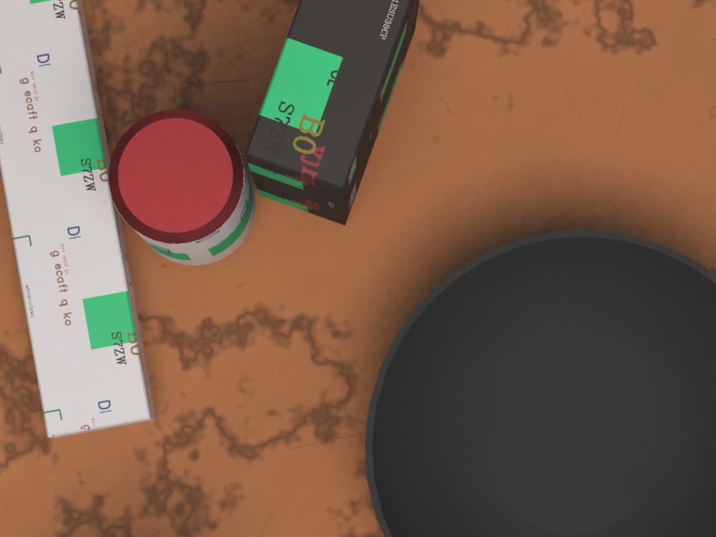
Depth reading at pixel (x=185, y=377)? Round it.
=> About 120 cm.
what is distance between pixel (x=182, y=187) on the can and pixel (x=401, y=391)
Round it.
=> About 15 cm.
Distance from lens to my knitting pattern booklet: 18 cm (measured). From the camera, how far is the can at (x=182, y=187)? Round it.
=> About 107 cm.
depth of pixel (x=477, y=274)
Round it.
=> About 115 cm.
